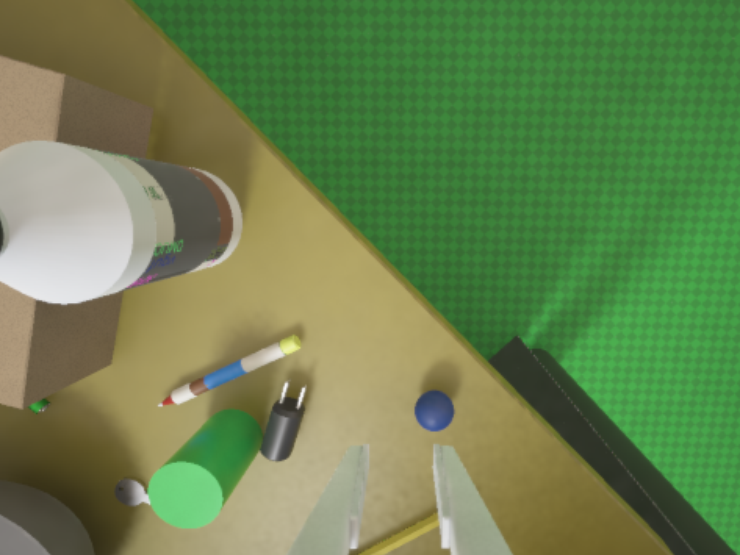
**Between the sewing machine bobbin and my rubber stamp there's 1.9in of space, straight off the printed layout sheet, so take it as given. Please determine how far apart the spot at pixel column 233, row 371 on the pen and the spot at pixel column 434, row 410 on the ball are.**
5.8in.

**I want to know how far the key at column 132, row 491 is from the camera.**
13.5in.

